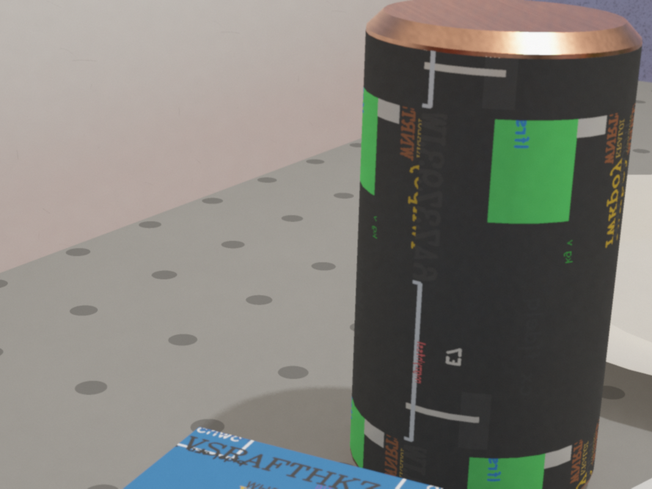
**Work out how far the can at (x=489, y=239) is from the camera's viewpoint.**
The depth is 0.265 meters.

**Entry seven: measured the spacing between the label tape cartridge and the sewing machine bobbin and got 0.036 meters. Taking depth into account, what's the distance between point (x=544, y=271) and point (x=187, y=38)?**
Looks like 0.427 meters.

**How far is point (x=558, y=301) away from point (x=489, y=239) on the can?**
They're about 0.024 meters apart.

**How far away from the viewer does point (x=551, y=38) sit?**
About 0.254 meters from the camera.

